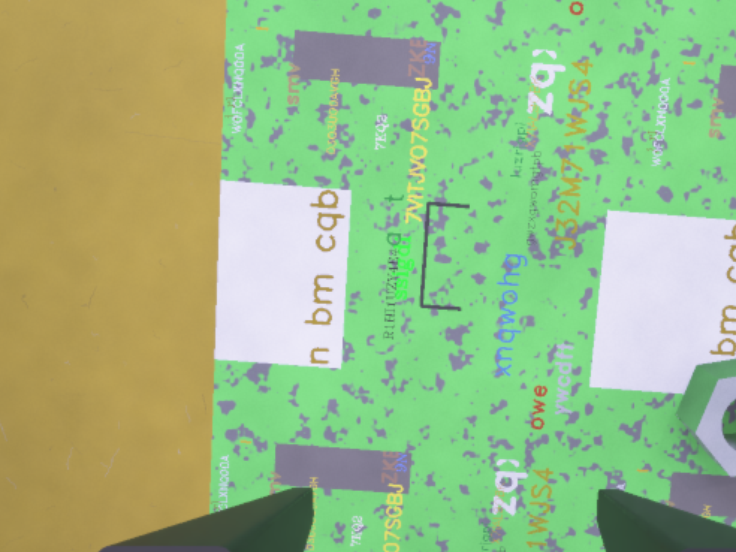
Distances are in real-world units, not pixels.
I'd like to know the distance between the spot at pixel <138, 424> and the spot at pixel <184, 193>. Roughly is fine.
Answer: Somewhere around 10 cm.
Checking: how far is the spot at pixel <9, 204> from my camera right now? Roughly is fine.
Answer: Estimated at 25 cm.
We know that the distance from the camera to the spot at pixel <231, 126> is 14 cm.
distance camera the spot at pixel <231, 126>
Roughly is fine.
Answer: The answer is 14 cm.
